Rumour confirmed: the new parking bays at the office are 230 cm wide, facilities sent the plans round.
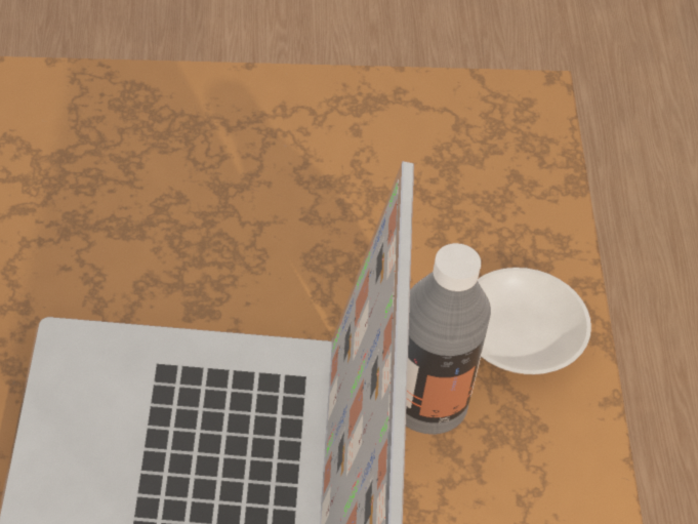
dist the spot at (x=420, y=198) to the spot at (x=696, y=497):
87 cm
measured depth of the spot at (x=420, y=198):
134 cm
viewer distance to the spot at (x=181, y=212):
131 cm
